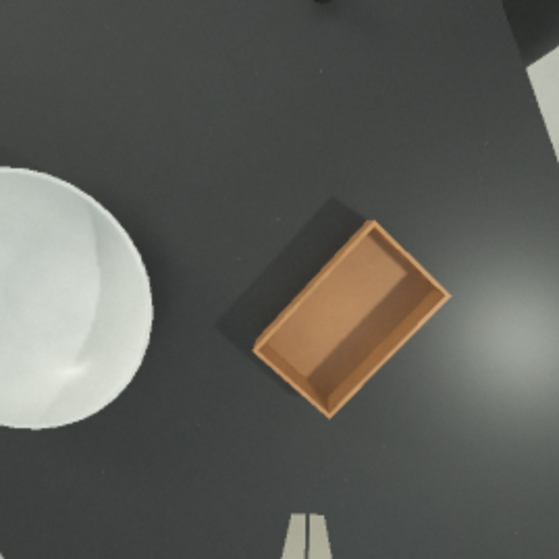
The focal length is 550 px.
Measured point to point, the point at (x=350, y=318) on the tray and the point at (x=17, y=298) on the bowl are 25.5 cm apart.
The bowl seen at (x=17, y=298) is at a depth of 43.3 cm.
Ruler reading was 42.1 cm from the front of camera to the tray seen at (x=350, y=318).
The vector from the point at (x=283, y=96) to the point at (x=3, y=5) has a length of 20.2 cm.
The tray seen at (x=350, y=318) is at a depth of 42.1 cm.
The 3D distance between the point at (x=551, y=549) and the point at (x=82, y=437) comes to 40.8 cm.
